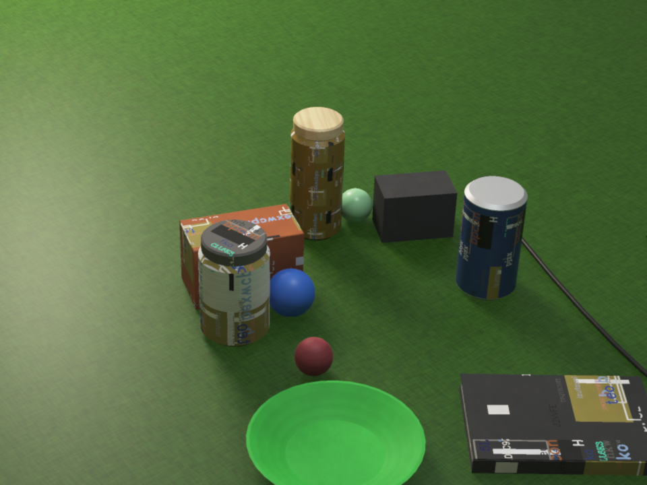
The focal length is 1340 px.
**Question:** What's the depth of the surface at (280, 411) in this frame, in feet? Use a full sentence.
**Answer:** The surface at (280, 411) sits 4.1 ft from the camera.

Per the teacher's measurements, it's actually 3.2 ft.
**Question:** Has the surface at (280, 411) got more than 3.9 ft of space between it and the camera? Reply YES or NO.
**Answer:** NO

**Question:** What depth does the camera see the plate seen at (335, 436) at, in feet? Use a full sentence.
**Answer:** The scene depth at the plate seen at (335, 436) is 3.2 ft.

